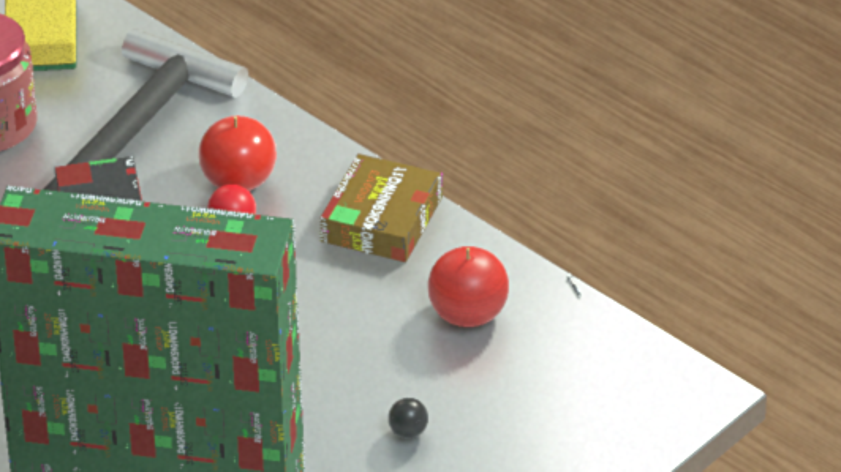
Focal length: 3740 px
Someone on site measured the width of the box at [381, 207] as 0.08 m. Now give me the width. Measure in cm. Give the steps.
Actual size = 8.0 cm (given)
No estimate is needed, so the answer is 8.0 cm.
